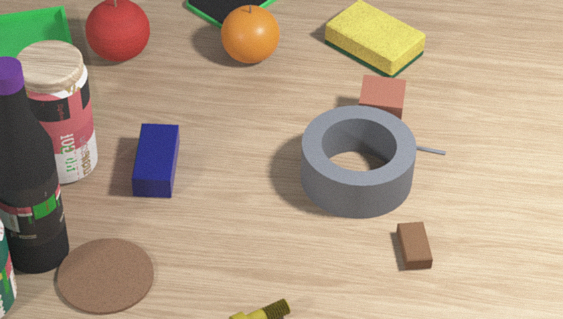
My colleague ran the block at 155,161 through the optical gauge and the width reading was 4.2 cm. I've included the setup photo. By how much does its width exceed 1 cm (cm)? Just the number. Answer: 3.2
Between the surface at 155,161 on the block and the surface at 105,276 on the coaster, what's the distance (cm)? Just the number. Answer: 14.1
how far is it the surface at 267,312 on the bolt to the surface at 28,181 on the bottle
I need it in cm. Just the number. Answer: 24.8
